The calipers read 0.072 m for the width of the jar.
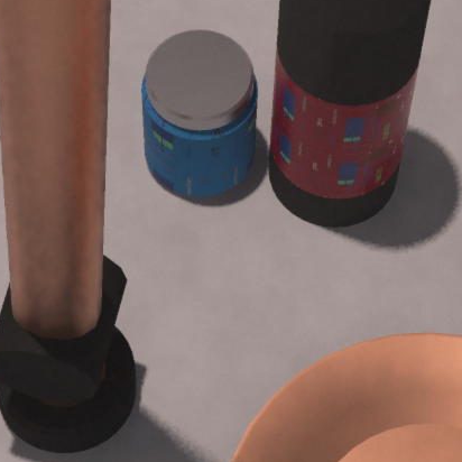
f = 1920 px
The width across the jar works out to 0.072 m.
